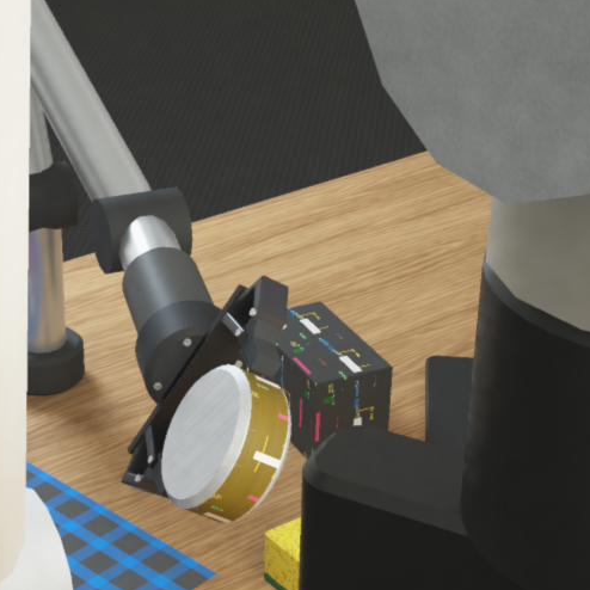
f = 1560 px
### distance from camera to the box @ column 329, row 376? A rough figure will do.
1.18 m.

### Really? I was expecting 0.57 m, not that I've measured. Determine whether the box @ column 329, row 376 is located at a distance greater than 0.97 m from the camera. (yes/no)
Yes.

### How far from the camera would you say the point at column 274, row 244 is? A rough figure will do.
1.55 m.

